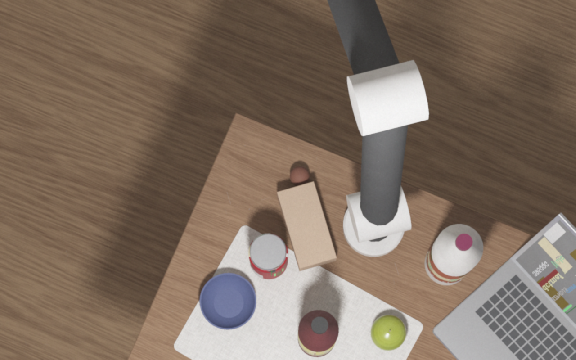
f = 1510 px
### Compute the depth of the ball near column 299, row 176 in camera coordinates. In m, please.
Around 3.01 metres.

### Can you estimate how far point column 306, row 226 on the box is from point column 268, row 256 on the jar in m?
They're about 0.13 metres apart.

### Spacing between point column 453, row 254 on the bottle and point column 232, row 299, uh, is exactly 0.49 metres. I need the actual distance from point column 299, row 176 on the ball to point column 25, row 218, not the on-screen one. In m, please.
I get 1.07 metres.

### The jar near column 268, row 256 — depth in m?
It's 2.86 metres away.

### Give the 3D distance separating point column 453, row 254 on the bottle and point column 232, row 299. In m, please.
Straight line: 0.49 metres.

